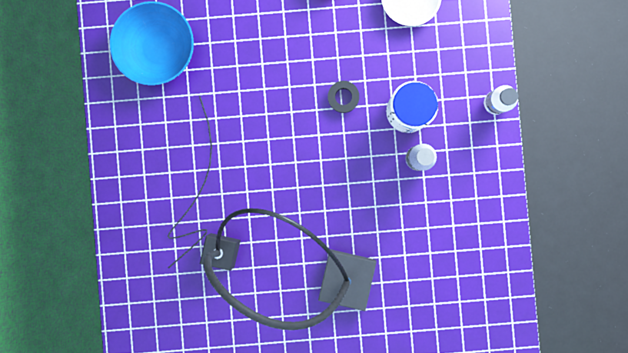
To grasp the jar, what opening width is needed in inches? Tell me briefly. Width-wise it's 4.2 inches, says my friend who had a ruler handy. 4.2 inches wide.
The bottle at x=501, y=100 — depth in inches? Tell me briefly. The camera is 63.9 inches from the bottle at x=501, y=100.
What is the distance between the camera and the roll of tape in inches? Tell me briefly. The depth is 68.6 inches.
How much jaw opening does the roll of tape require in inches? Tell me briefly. 3.1 inches wide.
